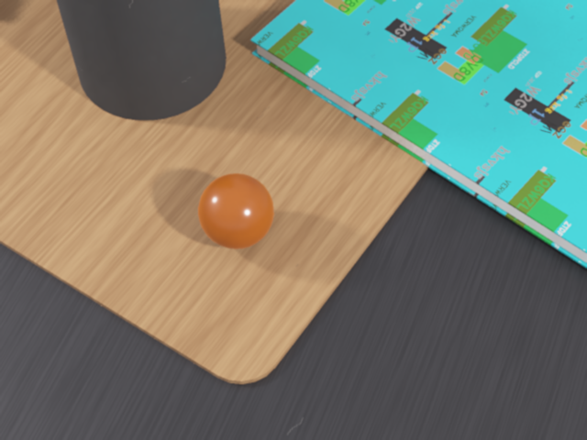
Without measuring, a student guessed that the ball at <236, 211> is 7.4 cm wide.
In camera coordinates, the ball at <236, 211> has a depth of 47 cm.
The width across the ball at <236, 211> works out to 3 cm.
